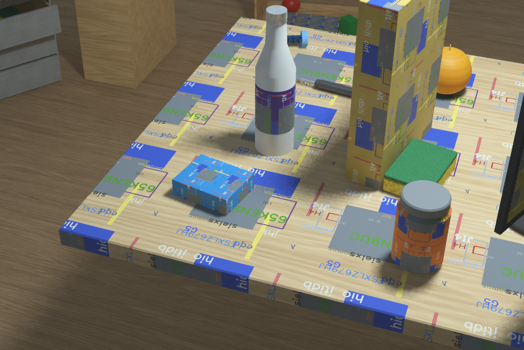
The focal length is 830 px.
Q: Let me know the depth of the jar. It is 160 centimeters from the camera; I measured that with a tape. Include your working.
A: Depth = 160.0 cm (your figure)
No estimate is needed, so the answer is 160.0 cm.
